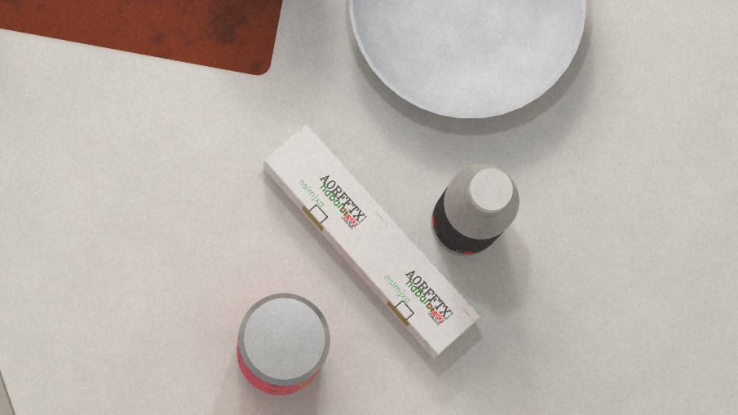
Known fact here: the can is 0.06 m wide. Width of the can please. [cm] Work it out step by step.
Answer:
Physical size = 6.0 cm (given)
So the width is 6.0 cm.
